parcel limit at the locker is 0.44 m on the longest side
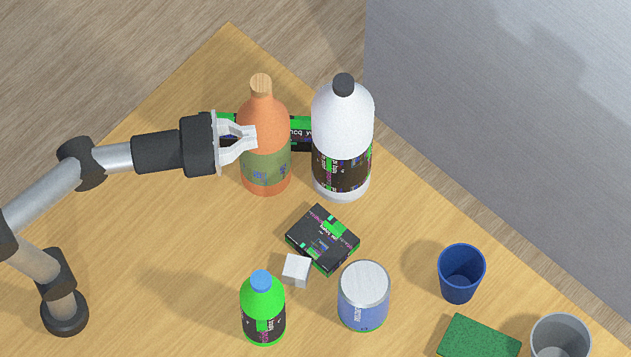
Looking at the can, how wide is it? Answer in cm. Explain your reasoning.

Distance ≈ 274.6 cm
Edges: (338, 295), (389, 296)
Span in the image = √((389 - 338)² + (296 - 295)²) = 51 px
Focal length ≈ 1970 px
Physical span = distance · span in the image / focal length = 274.6 · 51 / 1970 = 7.1 cm
